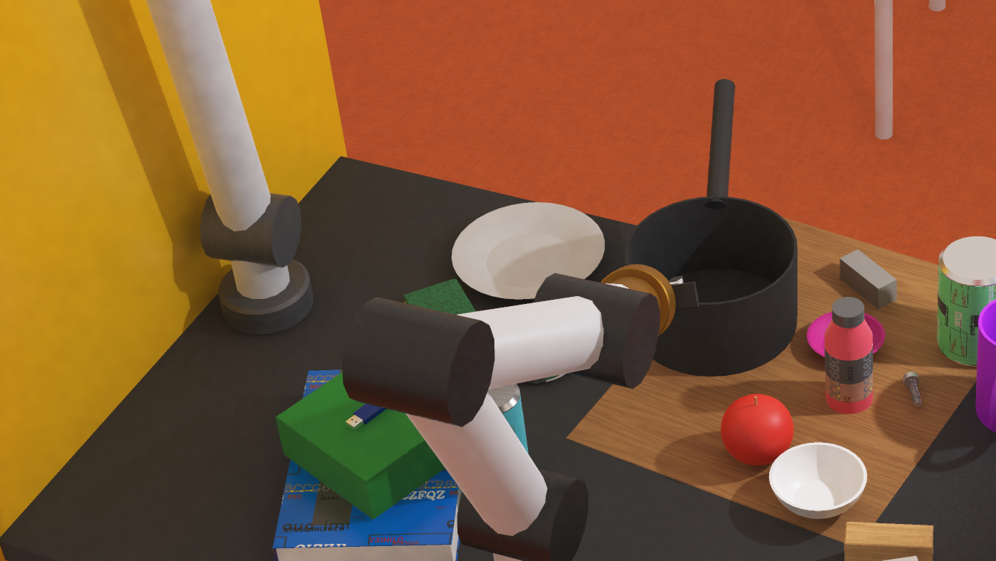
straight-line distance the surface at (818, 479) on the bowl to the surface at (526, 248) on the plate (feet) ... 1.5
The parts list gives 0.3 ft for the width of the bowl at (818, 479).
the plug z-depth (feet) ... 7.5
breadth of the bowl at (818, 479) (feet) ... 0.3
